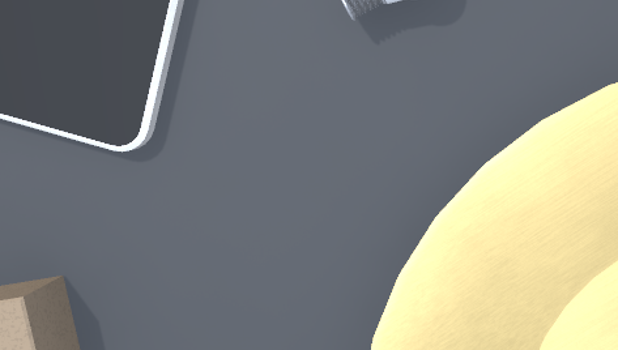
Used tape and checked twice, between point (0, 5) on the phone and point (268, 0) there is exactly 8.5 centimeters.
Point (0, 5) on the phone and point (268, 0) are 8.5 centimeters apart.
